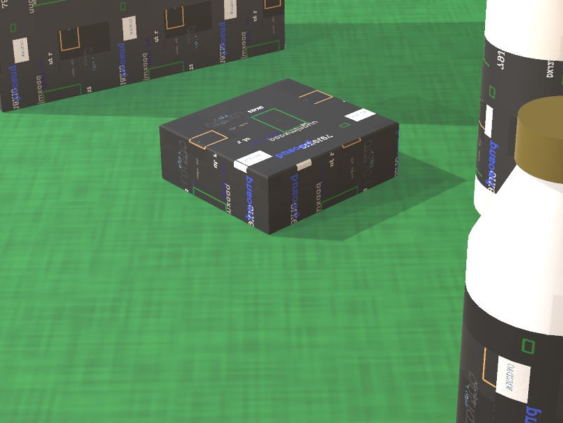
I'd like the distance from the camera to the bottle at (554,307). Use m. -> 0.356 metres
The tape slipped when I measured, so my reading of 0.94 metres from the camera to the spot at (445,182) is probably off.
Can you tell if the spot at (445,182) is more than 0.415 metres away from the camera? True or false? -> true
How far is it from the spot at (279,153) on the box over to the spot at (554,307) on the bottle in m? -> 0.24 metres
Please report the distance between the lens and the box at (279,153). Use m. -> 0.578 metres
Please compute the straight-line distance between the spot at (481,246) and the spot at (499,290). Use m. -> 0.014 metres
